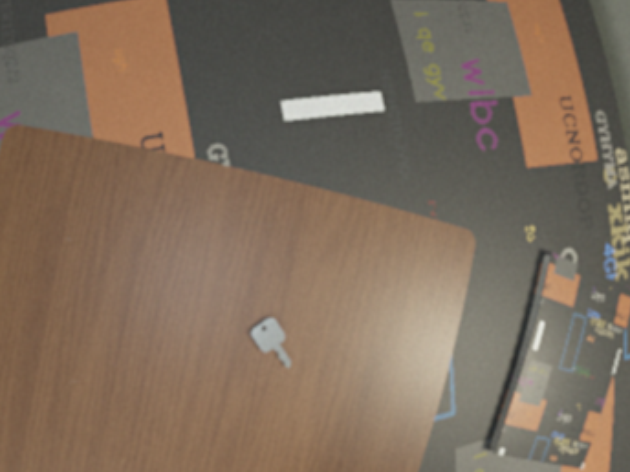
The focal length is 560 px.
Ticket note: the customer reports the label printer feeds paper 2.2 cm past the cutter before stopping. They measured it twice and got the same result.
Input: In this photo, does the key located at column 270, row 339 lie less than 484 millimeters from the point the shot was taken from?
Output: yes
